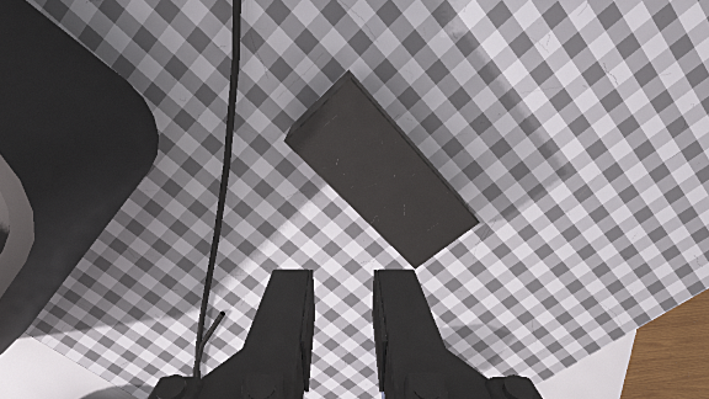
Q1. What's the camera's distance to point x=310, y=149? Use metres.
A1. Close to 0.163 meters.

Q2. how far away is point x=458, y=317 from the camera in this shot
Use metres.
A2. Roughly 0.248 meters.

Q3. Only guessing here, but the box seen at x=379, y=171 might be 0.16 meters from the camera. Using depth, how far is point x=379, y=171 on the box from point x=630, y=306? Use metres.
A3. About 0.203 meters, straight-line.

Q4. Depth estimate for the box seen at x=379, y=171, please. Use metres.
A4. Approximately 0.169 meters.

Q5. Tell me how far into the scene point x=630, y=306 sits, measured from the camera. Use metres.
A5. Its depth is about 0.249 meters.

